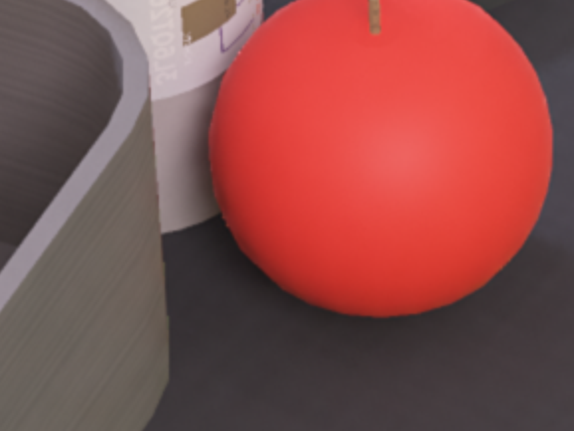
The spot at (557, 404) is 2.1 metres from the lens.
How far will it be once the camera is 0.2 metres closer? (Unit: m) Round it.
1.9

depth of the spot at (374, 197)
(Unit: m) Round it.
2.1

